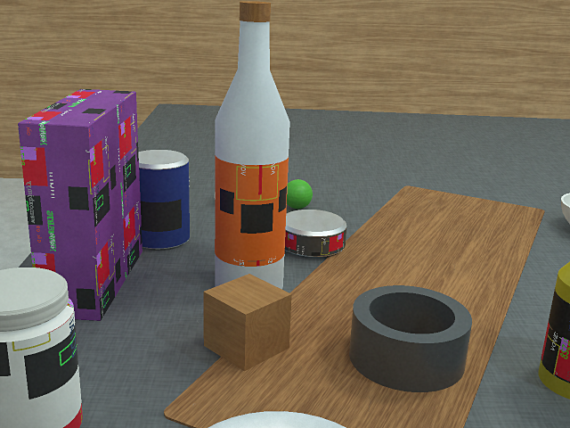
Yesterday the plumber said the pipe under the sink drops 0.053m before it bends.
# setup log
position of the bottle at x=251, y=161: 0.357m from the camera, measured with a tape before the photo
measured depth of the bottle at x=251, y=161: 0.357m.
